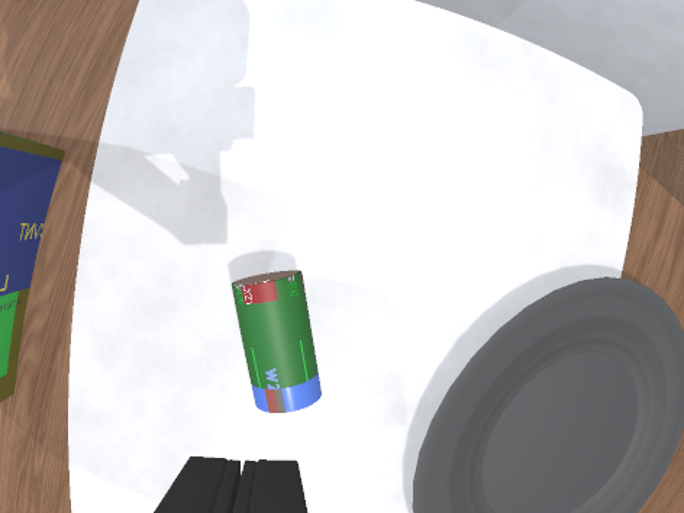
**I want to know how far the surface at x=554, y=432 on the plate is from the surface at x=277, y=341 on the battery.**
188 mm.

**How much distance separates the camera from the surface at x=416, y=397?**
227 mm.

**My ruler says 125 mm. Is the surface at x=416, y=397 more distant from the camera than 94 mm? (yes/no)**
Yes.

